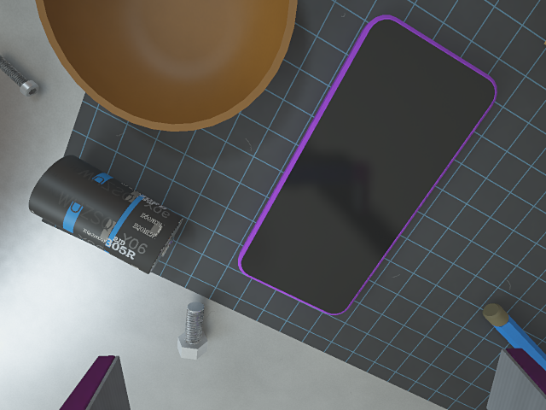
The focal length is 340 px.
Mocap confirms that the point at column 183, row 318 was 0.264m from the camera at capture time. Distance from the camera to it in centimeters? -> It's 26.4 centimetres, as stated.
